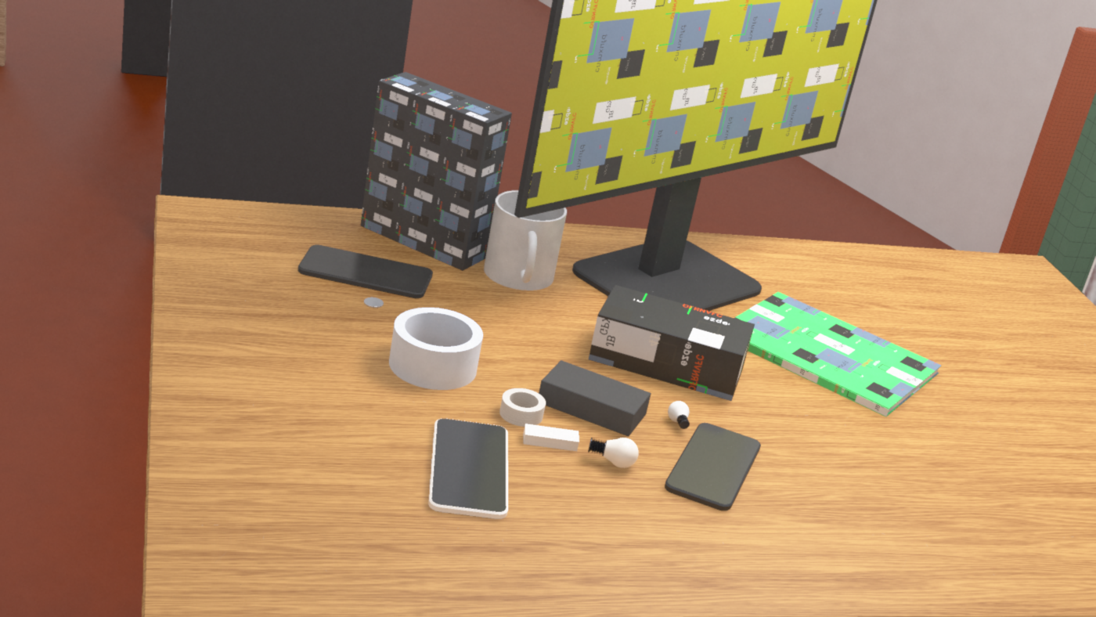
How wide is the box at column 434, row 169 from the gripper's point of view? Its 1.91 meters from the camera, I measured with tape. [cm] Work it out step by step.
Distance from the camera ≈ 191.0 cm (as stated)
Endpoints: (369, 160), (499, 182)
Span in the image = √((499 - 369)² + (182 - 160)²) = 132 px
Focal length ≈ 1510 px
Actual span = distance from the camera · span in the image / focal length = 191.0 · 132 / 1510 = 16.7 cm
